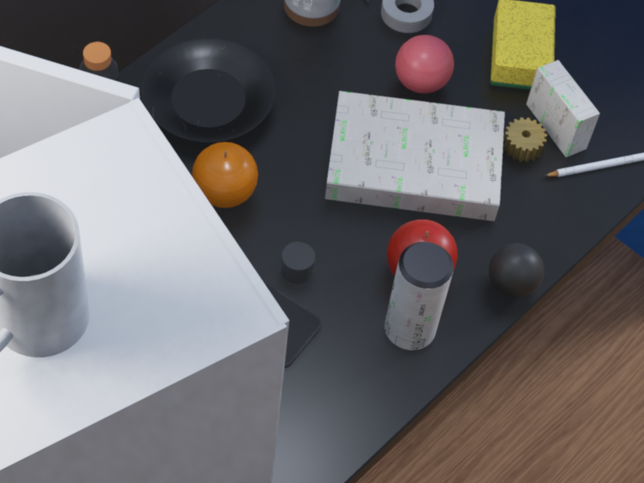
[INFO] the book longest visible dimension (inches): 7.4
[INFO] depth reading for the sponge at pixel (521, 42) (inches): 64.8
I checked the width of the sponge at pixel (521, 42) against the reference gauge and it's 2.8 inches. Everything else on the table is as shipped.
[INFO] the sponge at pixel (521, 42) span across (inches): 2.8
